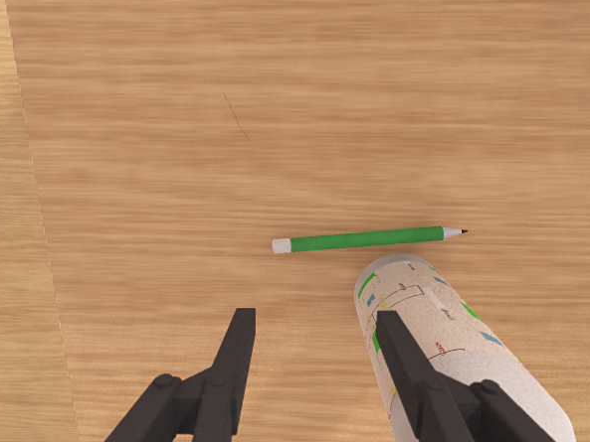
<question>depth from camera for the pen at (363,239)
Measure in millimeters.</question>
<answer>The camera is 245 millimeters from the pen at (363,239).</answer>
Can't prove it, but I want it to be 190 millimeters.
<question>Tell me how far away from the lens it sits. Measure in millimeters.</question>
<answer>Estimated at 245 millimeters.</answer>
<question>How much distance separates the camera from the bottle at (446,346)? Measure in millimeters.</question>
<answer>I'd say 153 millimeters.</answer>
